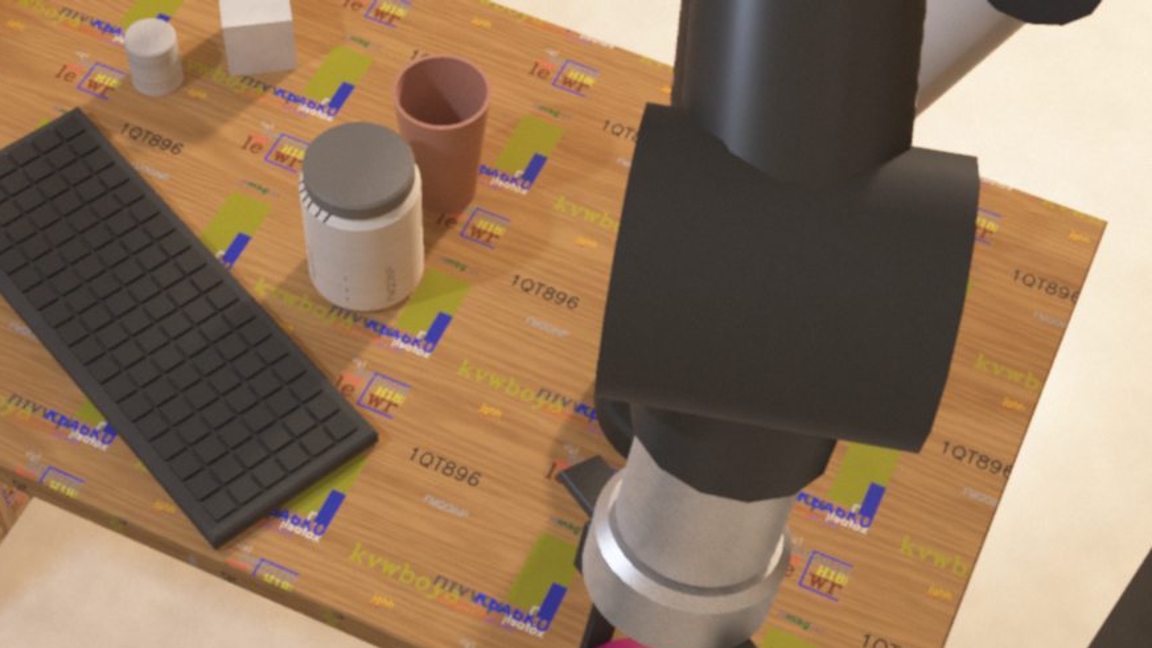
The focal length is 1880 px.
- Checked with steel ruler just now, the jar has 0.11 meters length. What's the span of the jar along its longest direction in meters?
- 0.11 meters.
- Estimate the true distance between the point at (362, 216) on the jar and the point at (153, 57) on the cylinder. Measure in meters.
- 0.22 meters.
